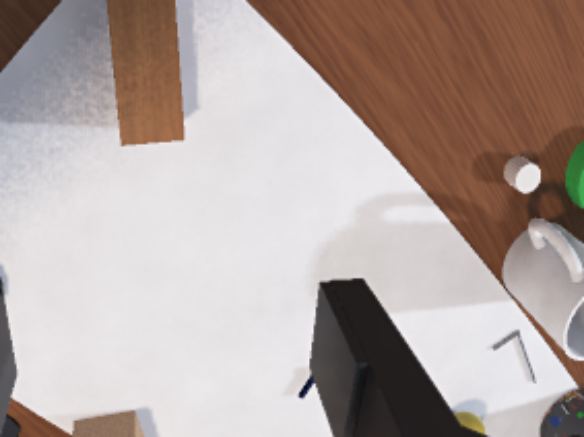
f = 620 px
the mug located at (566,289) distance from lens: 417 mm
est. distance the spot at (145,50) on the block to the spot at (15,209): 143 mm
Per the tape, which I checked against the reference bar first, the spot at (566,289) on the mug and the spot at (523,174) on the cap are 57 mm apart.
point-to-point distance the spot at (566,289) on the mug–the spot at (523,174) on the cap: 57 mm
